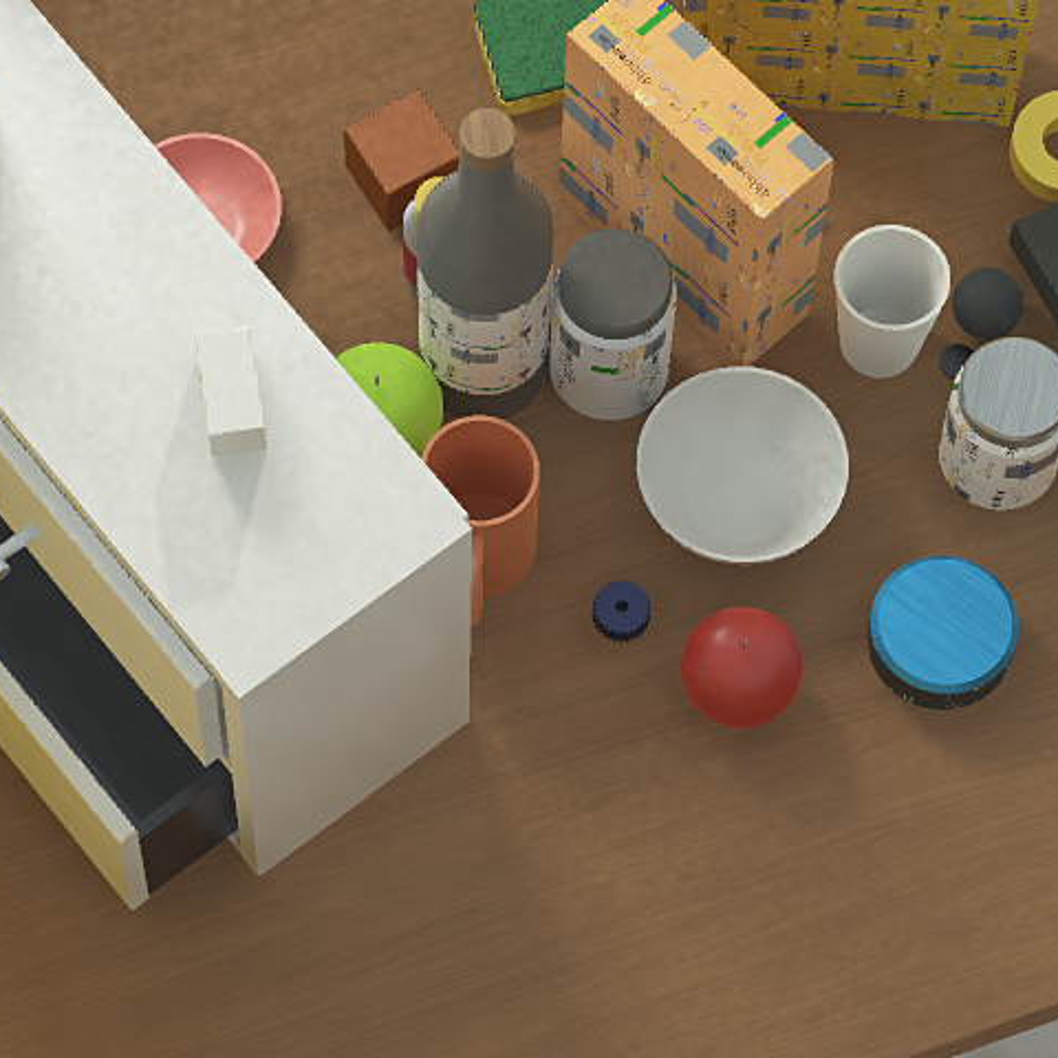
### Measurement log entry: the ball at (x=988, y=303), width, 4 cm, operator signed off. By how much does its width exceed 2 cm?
Going by the figure you gave, it's 2 cm.

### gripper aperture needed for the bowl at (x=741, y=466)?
The true width of the bowl at (x=741, y=466) is 11 cm.

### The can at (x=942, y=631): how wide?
The physical width of the can at (x=942, y=631) comes out to 8 cm.

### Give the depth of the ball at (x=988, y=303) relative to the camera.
The ball at (x=988, y=303) sits 278 cm from the camera.

